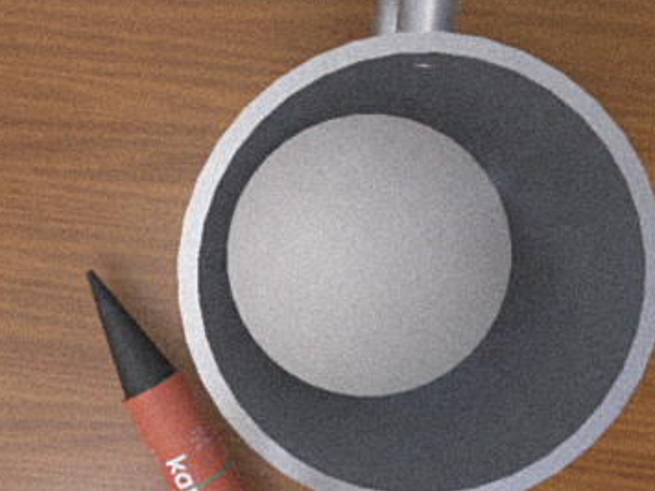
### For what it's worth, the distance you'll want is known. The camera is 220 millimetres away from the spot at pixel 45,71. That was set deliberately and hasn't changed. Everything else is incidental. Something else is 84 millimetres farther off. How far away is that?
That would be 304 millimetres.

